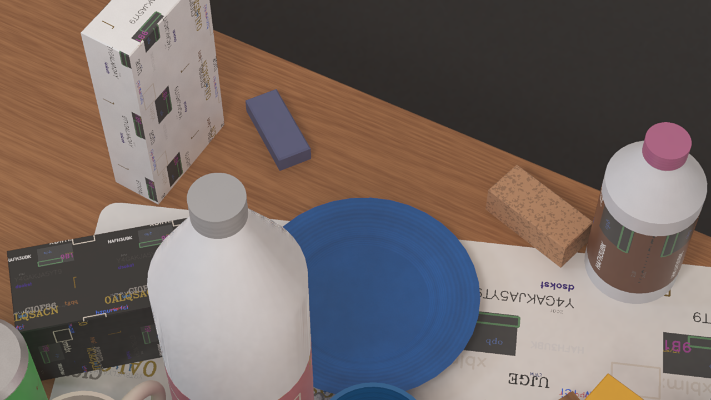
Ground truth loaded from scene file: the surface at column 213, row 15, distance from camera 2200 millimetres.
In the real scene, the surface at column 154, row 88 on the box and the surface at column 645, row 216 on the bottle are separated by 439 millimetres, point to point.
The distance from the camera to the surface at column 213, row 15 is 2200 millimetres.
